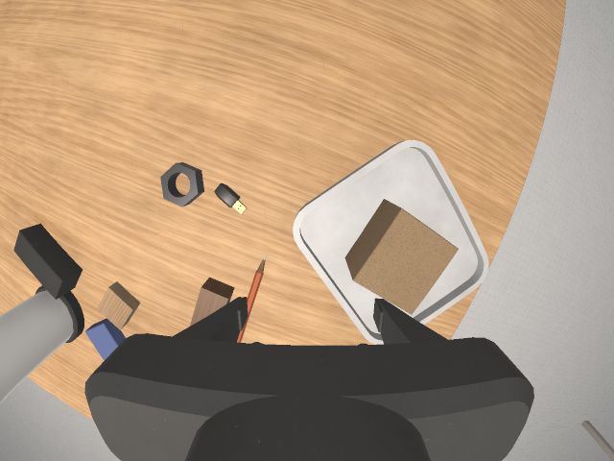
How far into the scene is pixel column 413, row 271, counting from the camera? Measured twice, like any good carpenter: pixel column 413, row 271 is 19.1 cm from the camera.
19.1 cm

